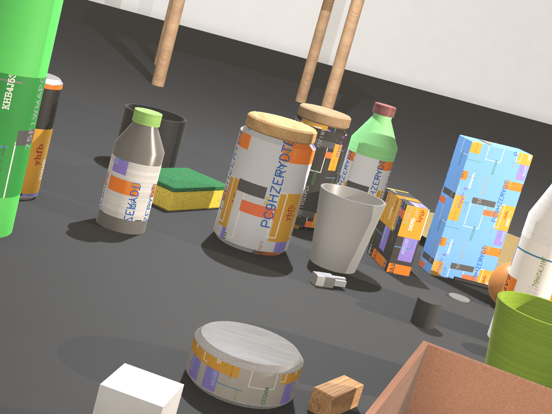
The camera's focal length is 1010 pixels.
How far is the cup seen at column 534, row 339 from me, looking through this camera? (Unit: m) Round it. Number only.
0.83
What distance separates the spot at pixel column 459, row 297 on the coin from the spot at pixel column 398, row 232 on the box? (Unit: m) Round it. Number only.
0.1
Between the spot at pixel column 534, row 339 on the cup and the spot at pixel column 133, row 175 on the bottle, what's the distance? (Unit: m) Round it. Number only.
0.45
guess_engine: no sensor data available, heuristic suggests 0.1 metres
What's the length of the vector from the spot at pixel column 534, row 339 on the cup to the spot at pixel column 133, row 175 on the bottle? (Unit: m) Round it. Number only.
0.45
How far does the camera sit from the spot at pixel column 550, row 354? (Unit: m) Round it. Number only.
0.83
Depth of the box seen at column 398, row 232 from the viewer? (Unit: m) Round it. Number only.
1.2
